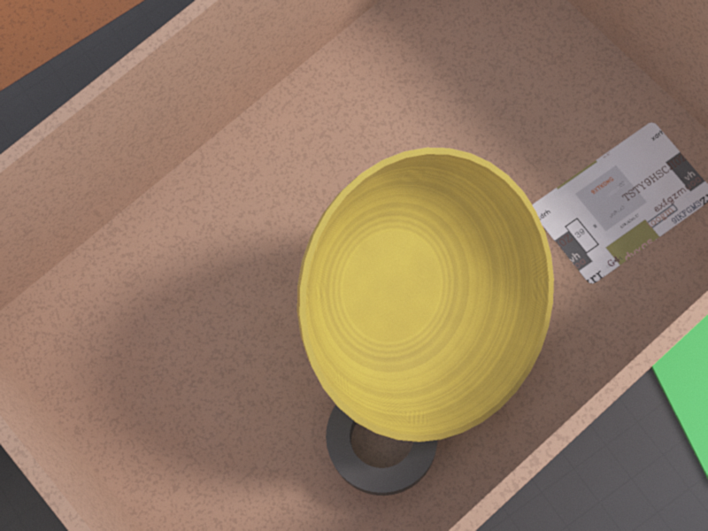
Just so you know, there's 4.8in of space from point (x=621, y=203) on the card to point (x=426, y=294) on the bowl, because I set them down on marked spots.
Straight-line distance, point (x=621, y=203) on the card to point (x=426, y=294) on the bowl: 4.8in.
